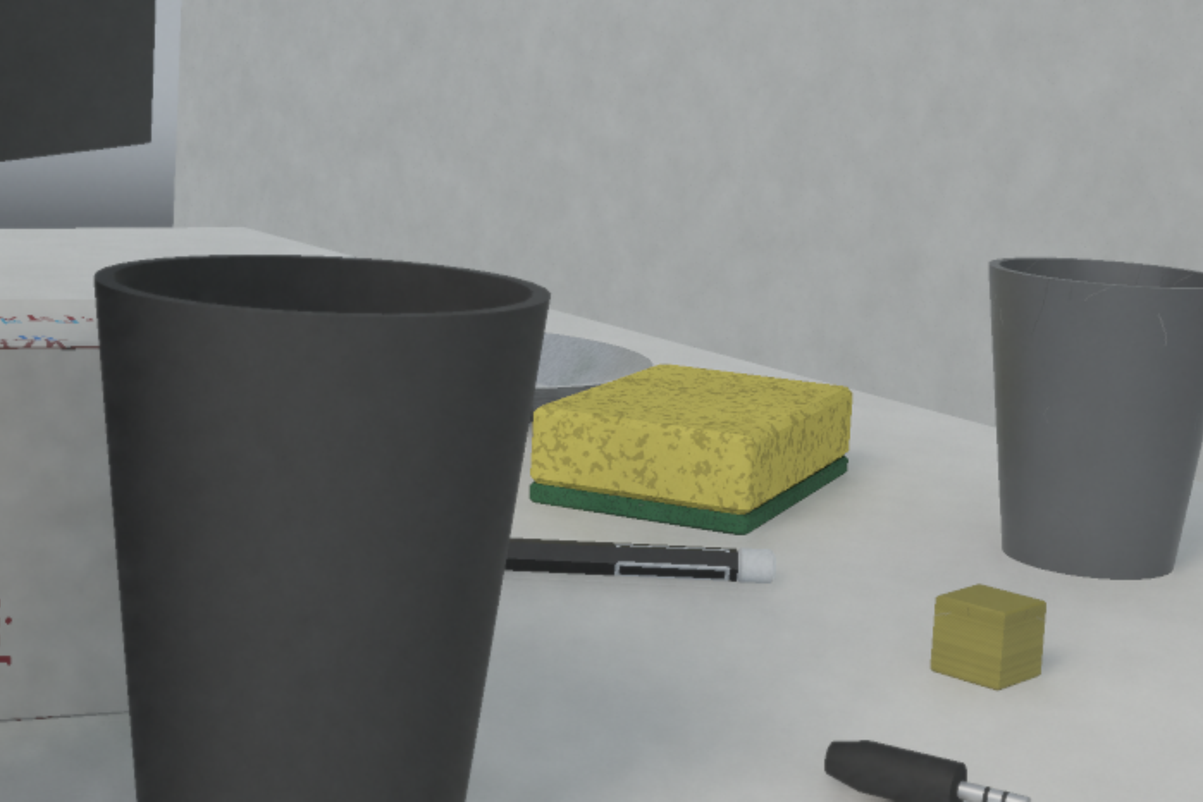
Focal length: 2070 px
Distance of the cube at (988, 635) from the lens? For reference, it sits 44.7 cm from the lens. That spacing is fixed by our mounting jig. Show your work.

Distance from the camera = 44.7 cm (your figure)
No estimate is needed, so the answer is 44.7 cm.
